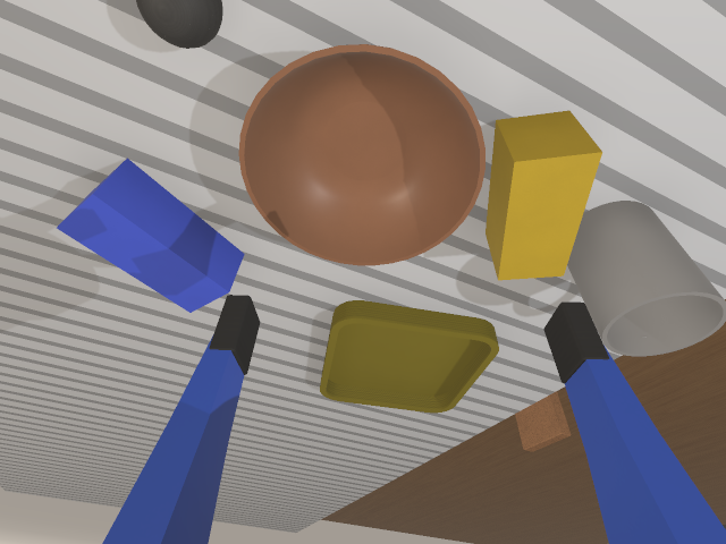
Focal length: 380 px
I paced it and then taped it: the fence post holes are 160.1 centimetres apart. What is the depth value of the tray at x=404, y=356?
About 44.4 centimetres
